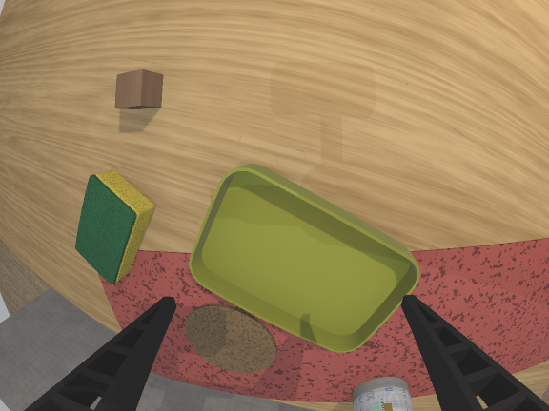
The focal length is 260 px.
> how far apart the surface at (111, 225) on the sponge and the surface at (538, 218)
Roughly 39.2 cm in a straight line.
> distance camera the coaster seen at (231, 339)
Its depth is about 24.2 cm.
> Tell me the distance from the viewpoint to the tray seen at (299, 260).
Looks like 20.3 cm.
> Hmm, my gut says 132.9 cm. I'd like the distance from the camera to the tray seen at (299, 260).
About 20.3 cm from the camera.
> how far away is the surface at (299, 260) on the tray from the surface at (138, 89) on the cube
Straight line: 18.5 cm.
